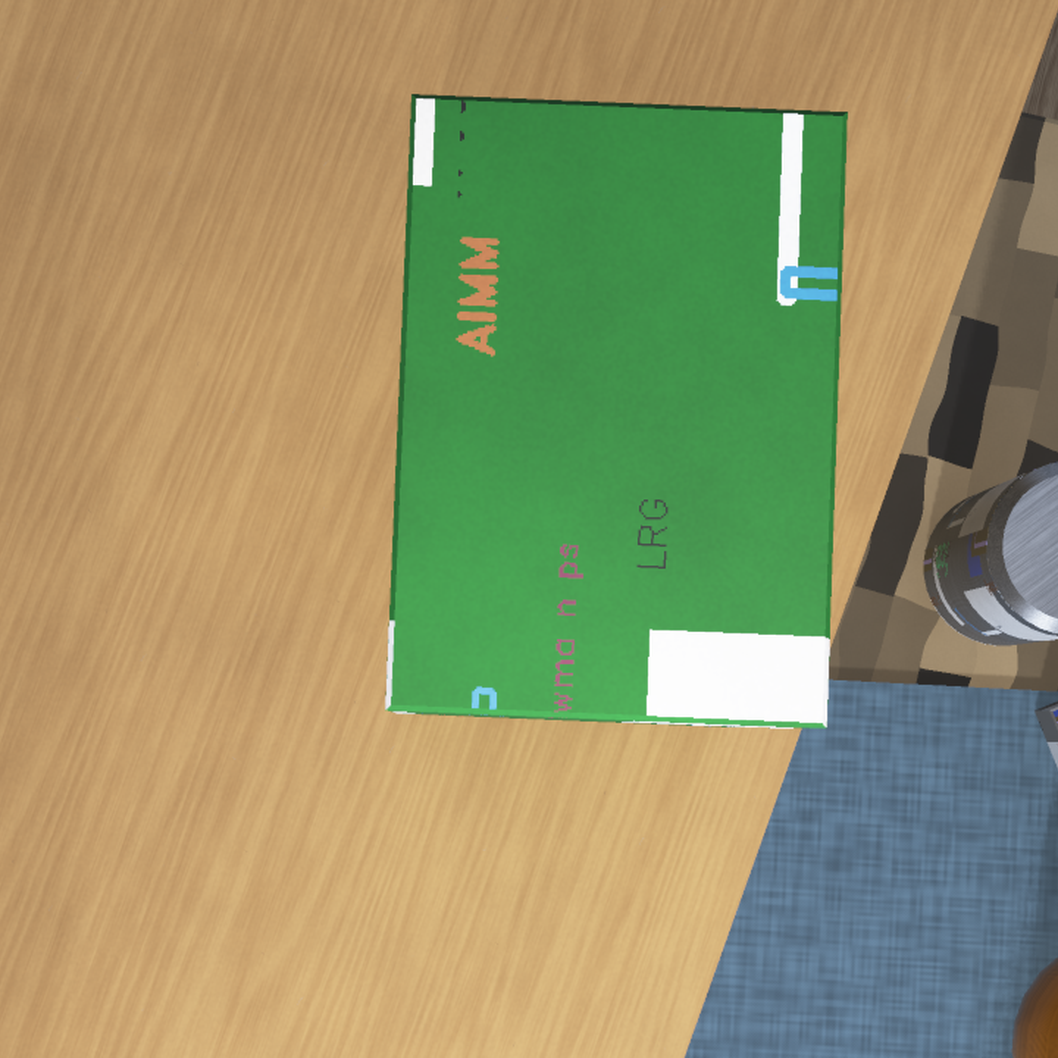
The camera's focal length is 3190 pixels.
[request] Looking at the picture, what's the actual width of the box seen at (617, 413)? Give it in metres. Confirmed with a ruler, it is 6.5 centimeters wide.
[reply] 0.065
